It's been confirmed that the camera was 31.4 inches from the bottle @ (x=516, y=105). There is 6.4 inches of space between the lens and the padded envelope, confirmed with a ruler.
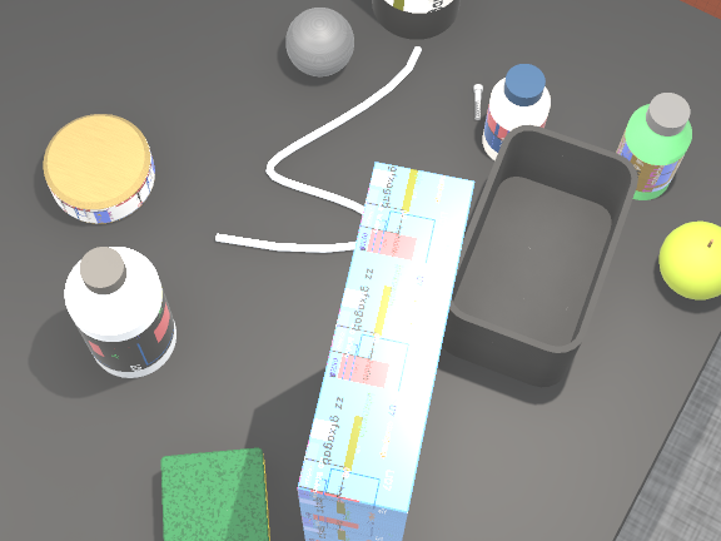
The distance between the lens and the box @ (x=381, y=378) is 21.2 inches.
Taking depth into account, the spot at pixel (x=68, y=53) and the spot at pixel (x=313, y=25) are 7 inches apart.
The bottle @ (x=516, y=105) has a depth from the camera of 31.4 inches.
